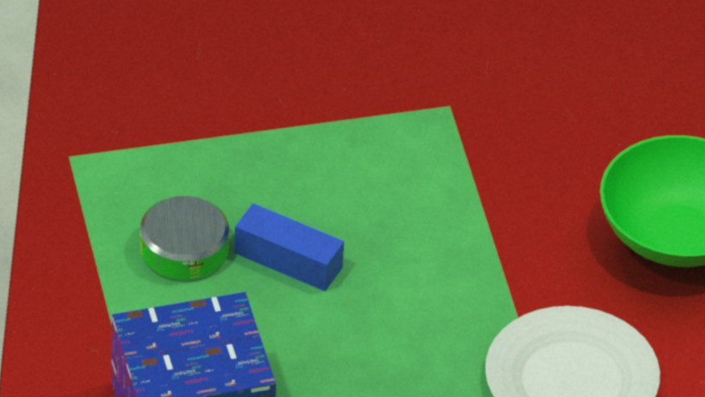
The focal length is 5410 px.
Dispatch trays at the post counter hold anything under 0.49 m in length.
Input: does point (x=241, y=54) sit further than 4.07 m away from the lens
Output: yes
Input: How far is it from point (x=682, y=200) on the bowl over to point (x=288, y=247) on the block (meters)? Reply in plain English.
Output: The segment joining point (x=682, y=200) on the bowl and point (x=288, y=247) on the block has a length of 0.4 m.
